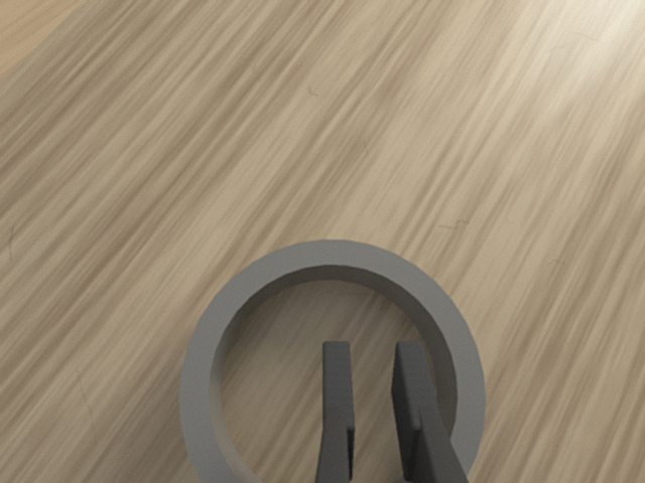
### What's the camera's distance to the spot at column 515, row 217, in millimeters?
193 millimeters.

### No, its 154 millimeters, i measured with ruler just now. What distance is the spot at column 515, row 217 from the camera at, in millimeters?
154 millimeters.

